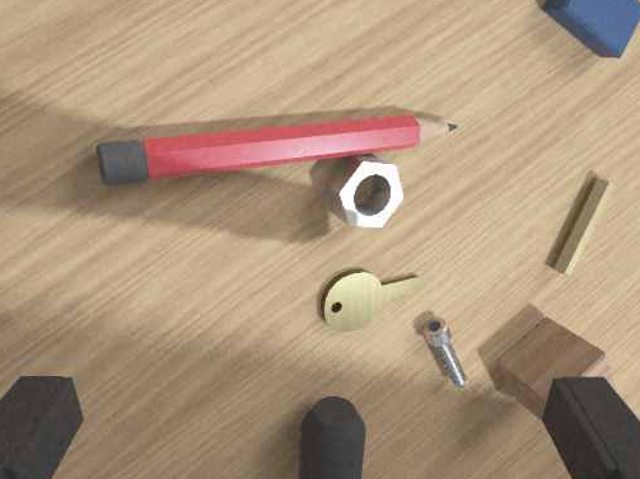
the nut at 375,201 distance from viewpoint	5.9 in
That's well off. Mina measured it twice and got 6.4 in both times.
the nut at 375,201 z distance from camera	6.4 in
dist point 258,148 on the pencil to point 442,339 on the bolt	4.3 in
